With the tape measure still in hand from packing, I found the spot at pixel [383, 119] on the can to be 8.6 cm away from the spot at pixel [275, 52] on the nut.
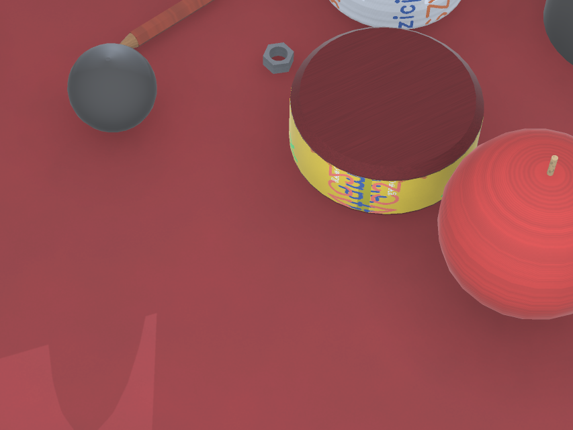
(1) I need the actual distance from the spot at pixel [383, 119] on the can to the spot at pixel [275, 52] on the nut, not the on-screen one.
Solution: 8.6 cm
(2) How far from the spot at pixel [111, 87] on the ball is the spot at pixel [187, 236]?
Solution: Around 7.3 cm
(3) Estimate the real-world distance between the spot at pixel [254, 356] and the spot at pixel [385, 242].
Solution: Around 8 cm
